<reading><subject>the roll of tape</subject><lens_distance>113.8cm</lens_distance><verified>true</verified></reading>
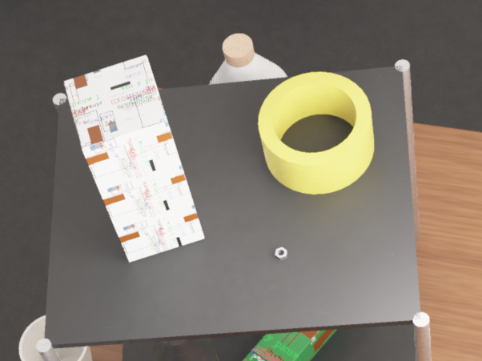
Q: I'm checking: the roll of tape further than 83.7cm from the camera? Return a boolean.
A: True
